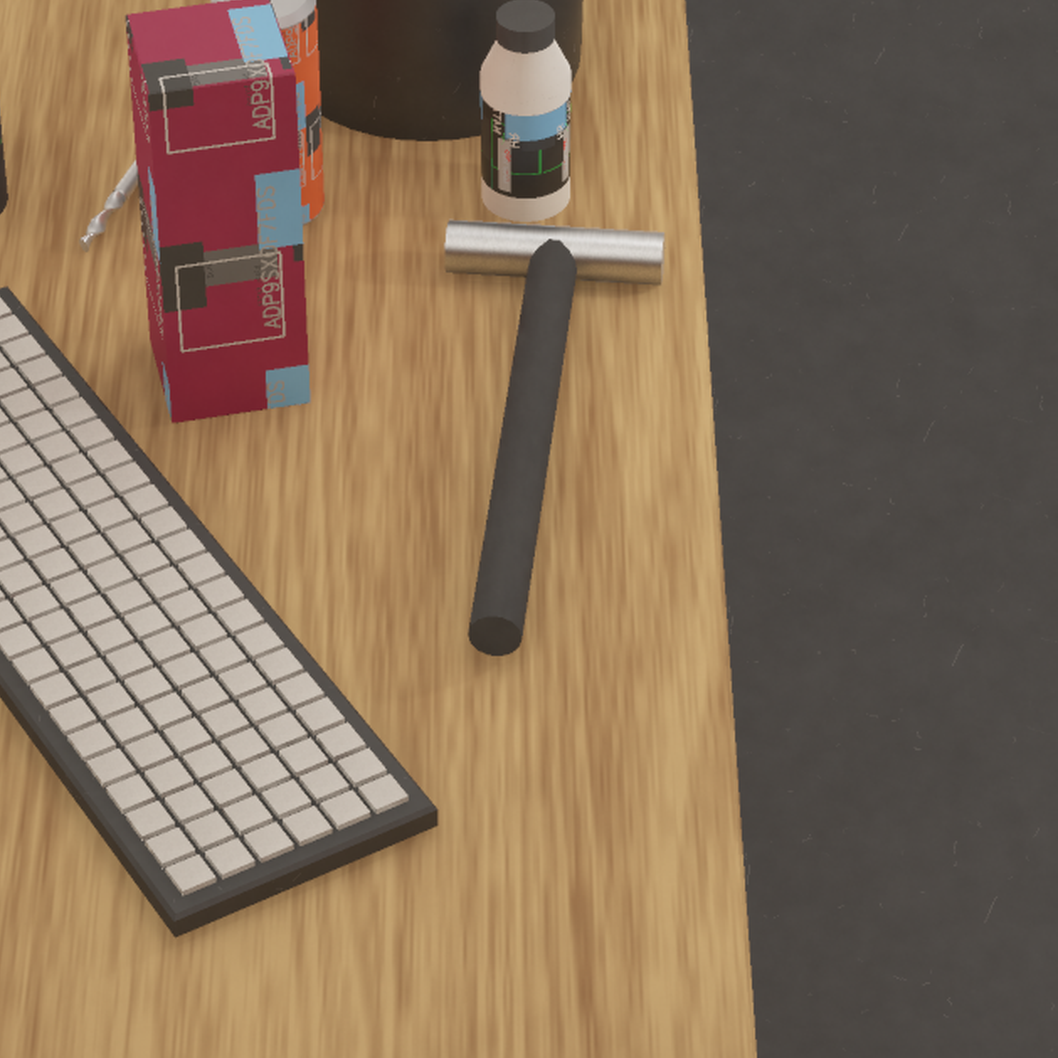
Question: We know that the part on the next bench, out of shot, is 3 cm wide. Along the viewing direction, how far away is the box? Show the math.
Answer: Real size ≈ 7.5 cm
Endpoints: (142, 215), (299, 203)
Apparent size = √((299 - 142)² + (215 - 203)²) = 157 px
Focal length ≈ 4190 px
Distance from the camera = focal length · real size / apparent size = 4190 · 7.5 / 157 = 200.2 cm
